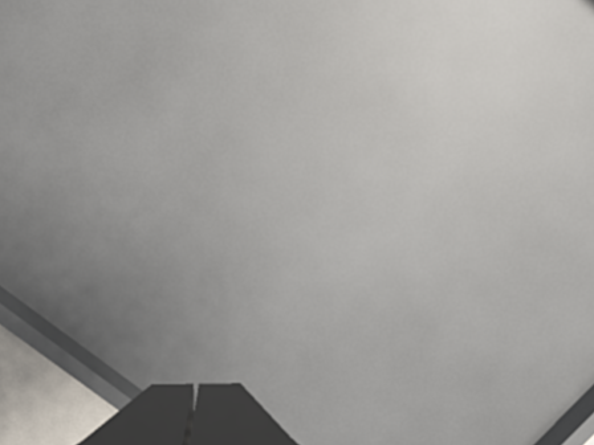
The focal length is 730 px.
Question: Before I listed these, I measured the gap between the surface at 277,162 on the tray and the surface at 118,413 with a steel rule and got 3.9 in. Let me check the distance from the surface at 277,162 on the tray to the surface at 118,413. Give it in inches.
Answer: 3.9 in

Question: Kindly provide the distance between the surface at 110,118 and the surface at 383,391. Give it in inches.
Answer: 3.7 in

